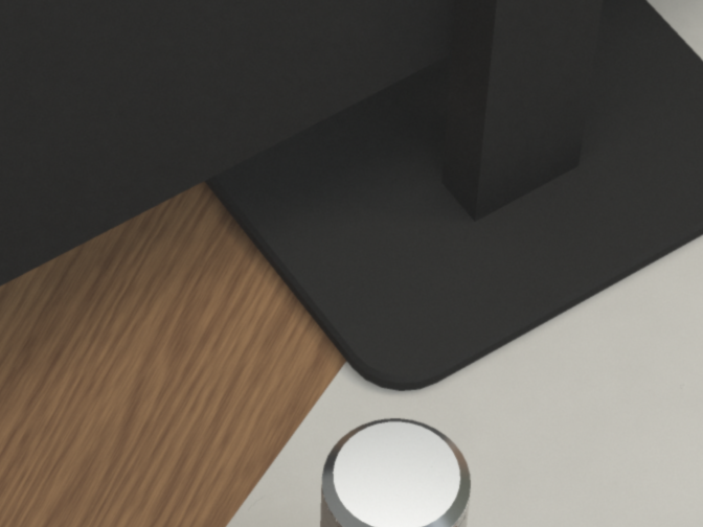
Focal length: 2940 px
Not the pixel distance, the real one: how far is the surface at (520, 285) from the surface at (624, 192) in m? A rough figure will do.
0.07 m

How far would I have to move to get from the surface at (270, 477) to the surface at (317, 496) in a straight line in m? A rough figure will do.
0.02 m

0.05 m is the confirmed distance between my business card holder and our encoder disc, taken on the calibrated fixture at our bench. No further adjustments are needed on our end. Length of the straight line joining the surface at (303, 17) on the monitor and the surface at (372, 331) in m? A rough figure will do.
0.16 m

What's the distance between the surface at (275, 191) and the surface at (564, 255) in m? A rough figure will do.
0.13 m

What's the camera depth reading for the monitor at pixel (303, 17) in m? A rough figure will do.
1.12 m

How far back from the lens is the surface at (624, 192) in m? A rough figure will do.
1.27 m

